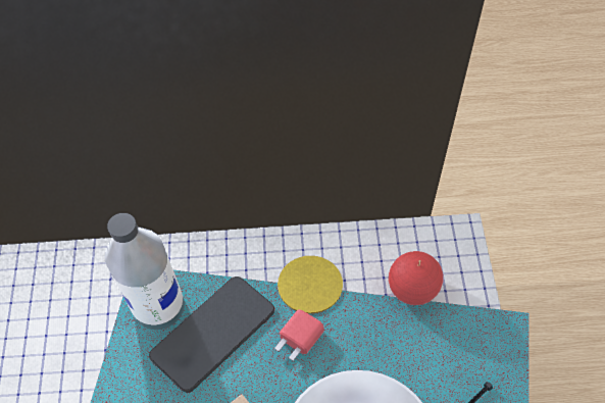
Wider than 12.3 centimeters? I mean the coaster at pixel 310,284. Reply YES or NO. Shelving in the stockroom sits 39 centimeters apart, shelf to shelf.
NO

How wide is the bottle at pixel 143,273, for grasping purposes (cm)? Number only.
6.5

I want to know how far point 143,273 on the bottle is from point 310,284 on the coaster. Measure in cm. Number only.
23.6

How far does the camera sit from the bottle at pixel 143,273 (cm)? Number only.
77.1

